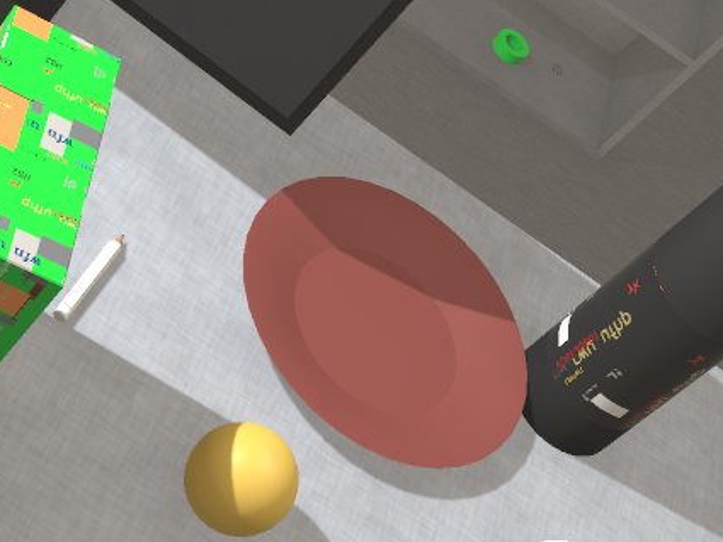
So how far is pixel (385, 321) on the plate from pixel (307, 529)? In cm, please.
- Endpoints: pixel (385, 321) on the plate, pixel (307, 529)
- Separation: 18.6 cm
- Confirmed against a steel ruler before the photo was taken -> 18.6 cm
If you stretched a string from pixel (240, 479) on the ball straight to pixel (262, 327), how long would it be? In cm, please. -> roughly 15.5 cm
